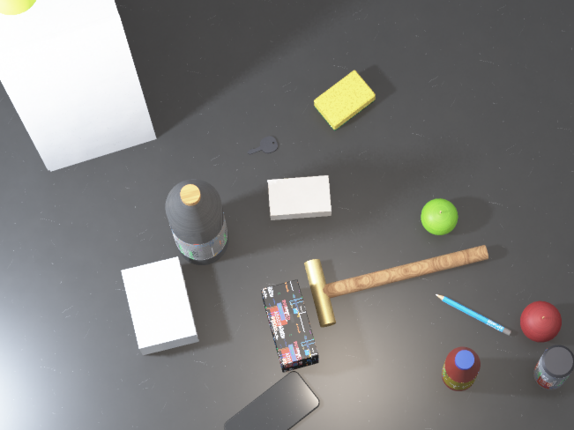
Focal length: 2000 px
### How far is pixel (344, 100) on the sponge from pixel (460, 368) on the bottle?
My estimate is 1.7 ft.

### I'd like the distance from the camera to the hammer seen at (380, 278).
Estimated at 10.8 ft.

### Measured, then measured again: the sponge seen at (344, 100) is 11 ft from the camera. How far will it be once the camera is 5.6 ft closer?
It works out to 5.4 ft.

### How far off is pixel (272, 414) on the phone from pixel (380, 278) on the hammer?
It comes to 0.9 ft.

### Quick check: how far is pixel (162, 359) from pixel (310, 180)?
1.3 ft

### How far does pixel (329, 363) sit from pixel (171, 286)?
Straight line: 0.9 ft.

